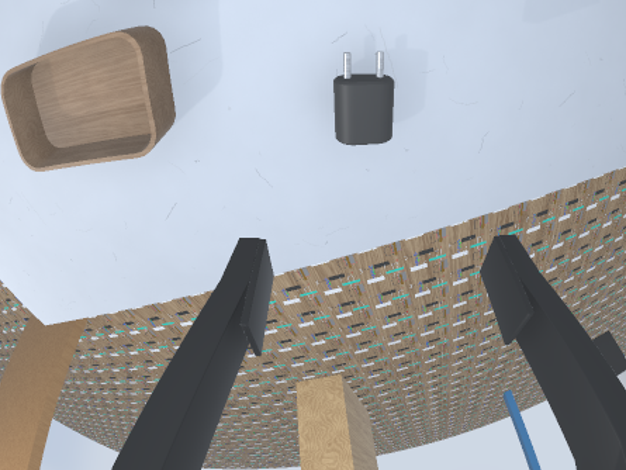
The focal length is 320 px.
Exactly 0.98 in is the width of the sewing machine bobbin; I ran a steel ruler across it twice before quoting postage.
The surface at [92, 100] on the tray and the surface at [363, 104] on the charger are 7.1 in apart.
